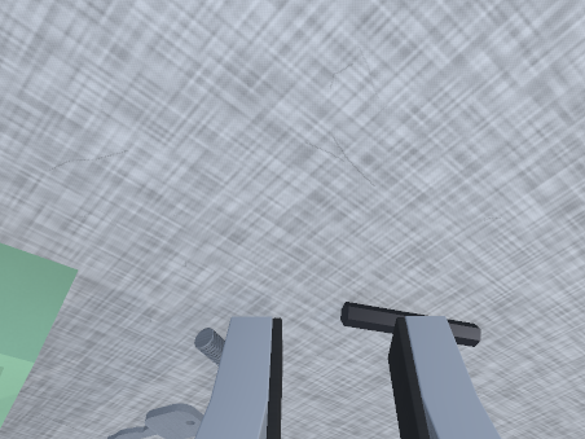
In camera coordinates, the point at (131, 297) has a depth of 16cm.
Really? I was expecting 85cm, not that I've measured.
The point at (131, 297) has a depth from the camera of 16cm.
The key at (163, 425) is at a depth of 21cm.
